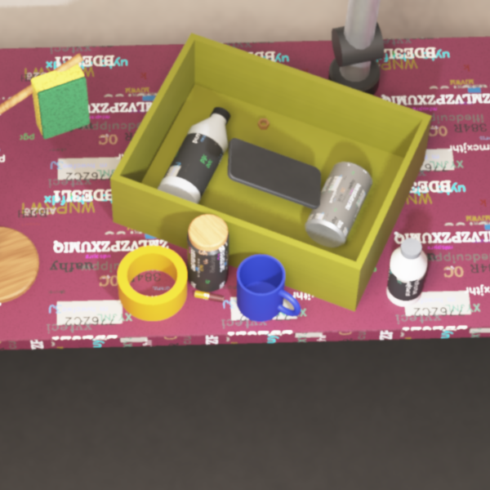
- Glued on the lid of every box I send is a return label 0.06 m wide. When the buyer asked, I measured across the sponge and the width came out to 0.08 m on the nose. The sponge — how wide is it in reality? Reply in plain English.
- The true width of the sponge is 0.08 m.
